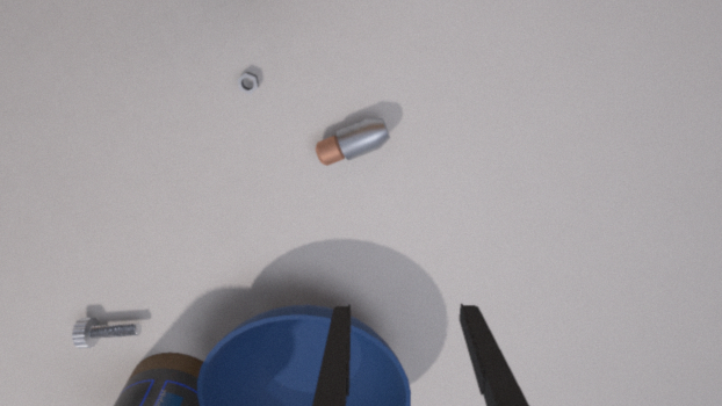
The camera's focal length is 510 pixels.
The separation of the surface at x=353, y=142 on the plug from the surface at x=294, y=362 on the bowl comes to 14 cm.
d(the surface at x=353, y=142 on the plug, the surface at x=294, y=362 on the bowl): 14 cm.
